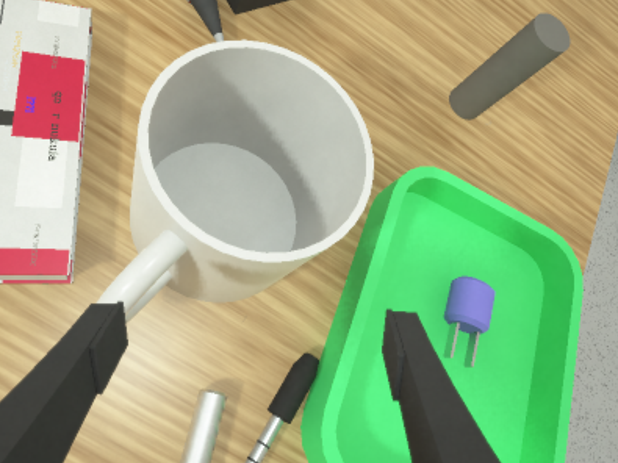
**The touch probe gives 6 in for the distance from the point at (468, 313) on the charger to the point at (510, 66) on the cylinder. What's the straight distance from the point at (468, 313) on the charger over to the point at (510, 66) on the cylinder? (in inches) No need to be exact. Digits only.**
6

